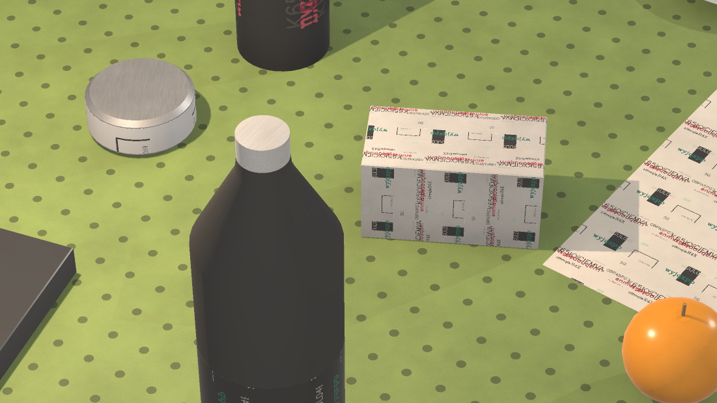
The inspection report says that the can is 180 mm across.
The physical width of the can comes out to 180 mm.
